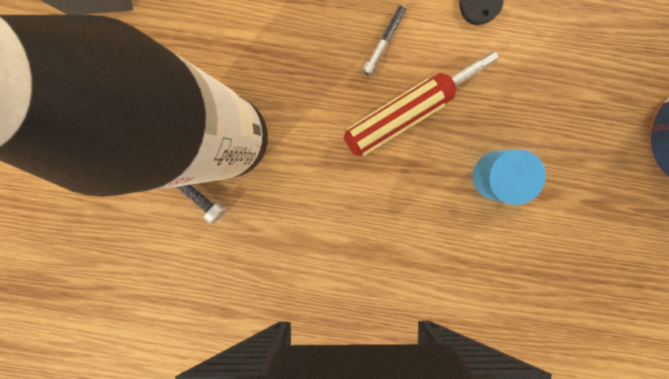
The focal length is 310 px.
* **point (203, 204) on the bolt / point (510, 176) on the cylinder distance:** 18.3 cm
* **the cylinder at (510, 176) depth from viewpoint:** 17.4 cm
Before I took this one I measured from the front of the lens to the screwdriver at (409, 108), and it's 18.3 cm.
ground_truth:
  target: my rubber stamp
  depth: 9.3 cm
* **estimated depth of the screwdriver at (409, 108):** 18.3 cm
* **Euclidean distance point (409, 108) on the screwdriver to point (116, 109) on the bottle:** 14.8 cm
